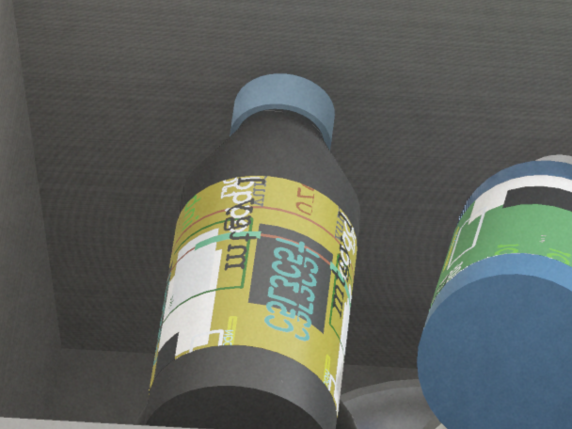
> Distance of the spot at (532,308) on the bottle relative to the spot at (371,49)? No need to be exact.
5 inches
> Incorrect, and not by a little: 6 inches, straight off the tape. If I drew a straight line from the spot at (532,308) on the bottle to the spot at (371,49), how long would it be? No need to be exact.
6 inches
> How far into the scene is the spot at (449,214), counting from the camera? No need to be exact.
59 inches
